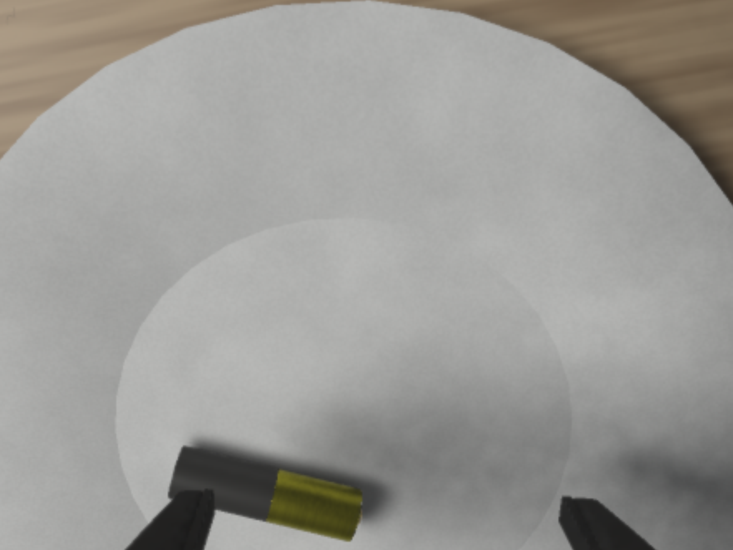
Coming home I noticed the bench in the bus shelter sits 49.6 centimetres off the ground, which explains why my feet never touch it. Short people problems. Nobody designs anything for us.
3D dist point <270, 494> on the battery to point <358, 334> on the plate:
4.7 centimetres
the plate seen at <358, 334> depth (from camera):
17 centimetres
